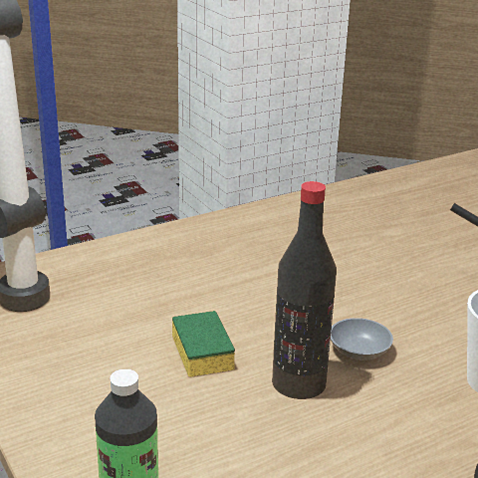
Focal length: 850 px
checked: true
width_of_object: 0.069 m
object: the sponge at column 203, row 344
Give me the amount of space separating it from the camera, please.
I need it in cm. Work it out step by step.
Actual size: about 6.9 cm (as stated)
Endpoints: (177, 347), (229, 339)
Apparent size = sqrt((229 - 177)^2 + (347 - 339)^2) = 53 px
Depth = focal length * actual size / apparent size = 850 * 6.9 / 53 = 110.7 cm
